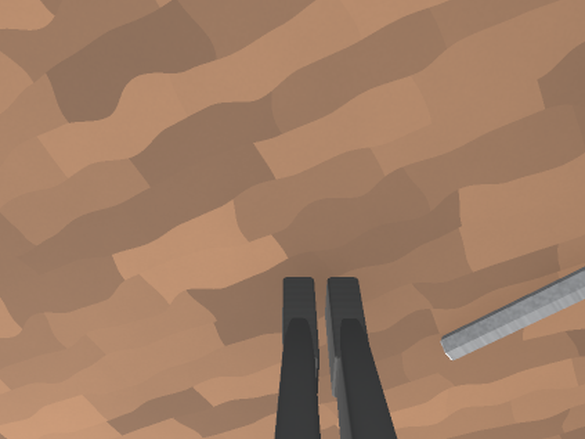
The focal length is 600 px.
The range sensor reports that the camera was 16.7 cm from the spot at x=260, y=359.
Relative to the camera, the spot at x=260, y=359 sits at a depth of 16.7 cm.
